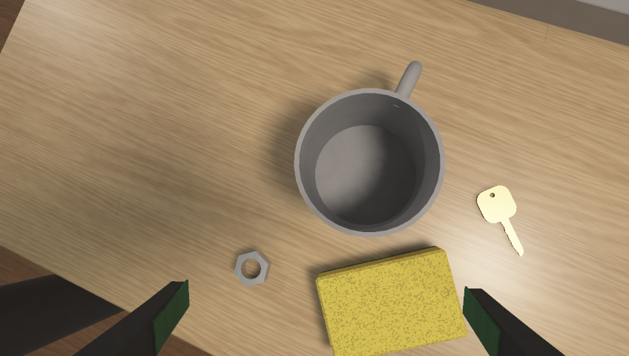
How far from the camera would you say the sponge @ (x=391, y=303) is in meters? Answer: 0.29 meters
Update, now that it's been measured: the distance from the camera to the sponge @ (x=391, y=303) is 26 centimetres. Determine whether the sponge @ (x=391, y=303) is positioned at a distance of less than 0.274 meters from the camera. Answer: Yes
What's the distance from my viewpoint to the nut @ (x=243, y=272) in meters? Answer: 0.29 meters
